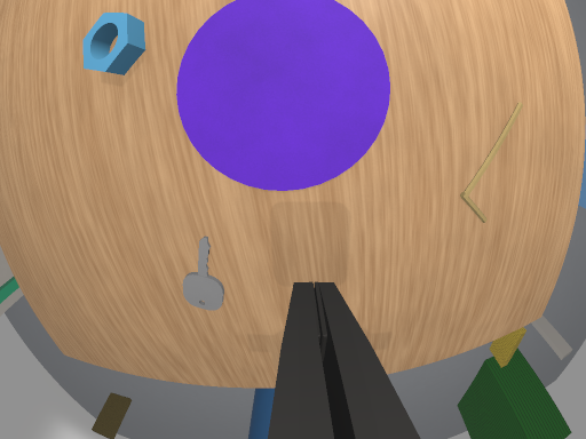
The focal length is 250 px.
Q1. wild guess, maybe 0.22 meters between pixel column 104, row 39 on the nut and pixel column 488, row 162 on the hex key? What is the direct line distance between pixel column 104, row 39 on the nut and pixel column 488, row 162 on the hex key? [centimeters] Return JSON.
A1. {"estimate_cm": 22.5}

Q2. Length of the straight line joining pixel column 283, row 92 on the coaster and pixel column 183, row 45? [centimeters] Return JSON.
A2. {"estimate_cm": 5.9}

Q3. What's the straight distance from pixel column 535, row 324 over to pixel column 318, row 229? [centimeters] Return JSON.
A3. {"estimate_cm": 227.1}

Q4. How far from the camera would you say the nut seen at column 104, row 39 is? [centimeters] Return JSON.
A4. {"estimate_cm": 8.4}

